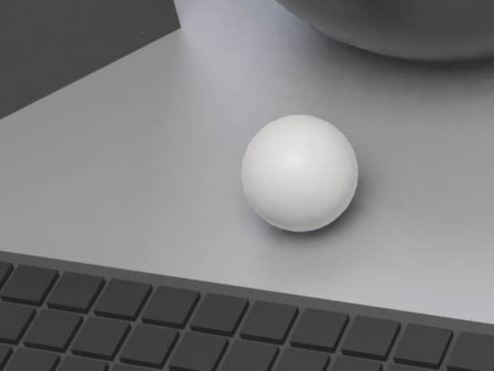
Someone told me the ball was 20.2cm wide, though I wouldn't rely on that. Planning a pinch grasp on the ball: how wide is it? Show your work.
Depth ≈ 80.6 cm
Edges: (258, 132), (340, 214)
Size in pixels = sqrt((340 - 258)^2 + (214 - 132)^2) = 116 px
Focal length ≈ 2210 px
Real size = depth * size in pixels / focal length = 80.6 * 116 / 2210 = 4.2 cm
